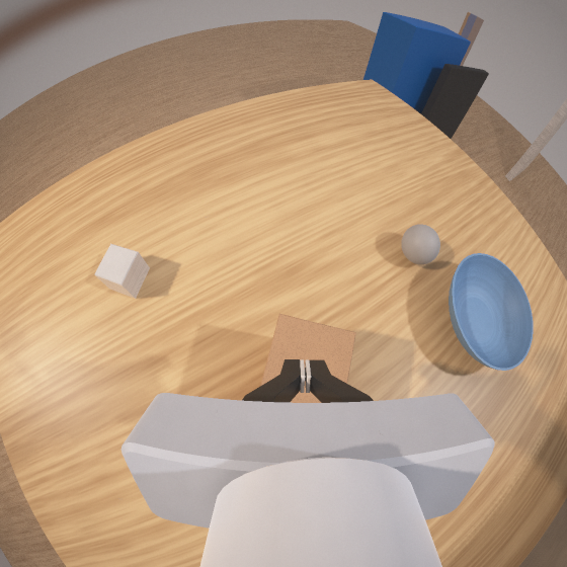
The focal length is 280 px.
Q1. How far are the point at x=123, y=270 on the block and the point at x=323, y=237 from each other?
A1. Close to 24.8 centimetres.

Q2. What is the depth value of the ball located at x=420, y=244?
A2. That's 31.6 centimetres.

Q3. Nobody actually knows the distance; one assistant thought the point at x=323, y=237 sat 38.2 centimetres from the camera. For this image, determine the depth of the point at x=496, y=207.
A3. Somewhere near 43.7 centimetres.

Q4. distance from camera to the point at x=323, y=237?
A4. It's about 36.1 centimetres away.

